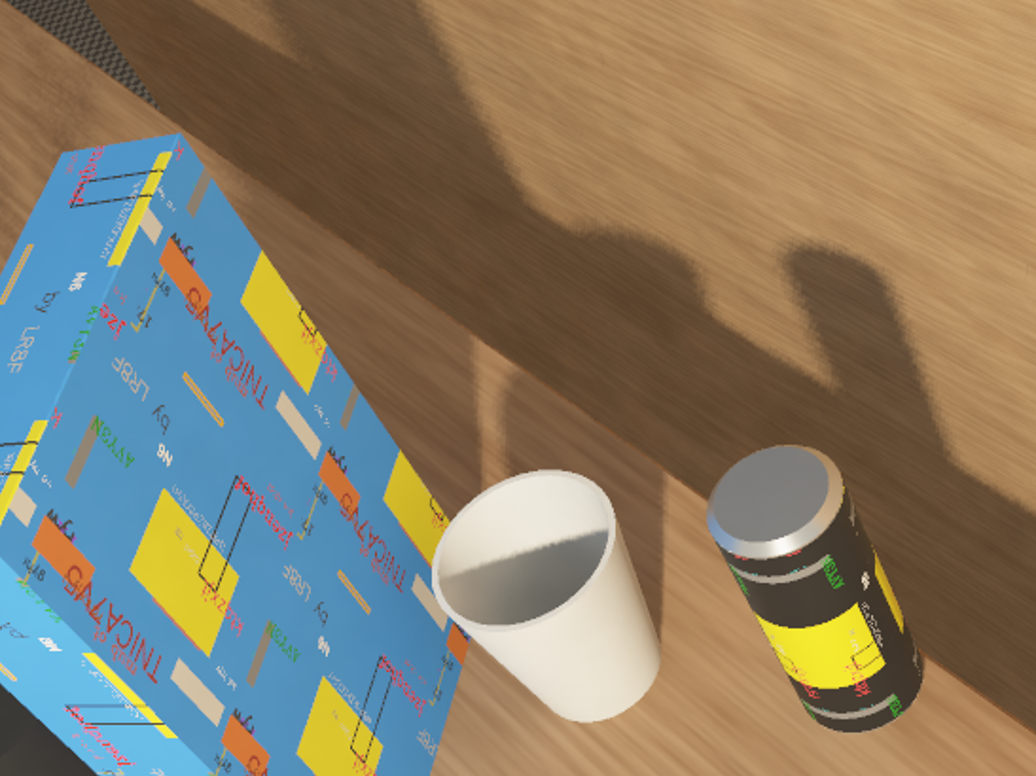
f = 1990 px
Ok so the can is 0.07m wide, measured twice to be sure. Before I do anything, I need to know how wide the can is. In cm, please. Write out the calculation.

Real size ~ 7.0 cm, as given
Answer: 7.0 cm
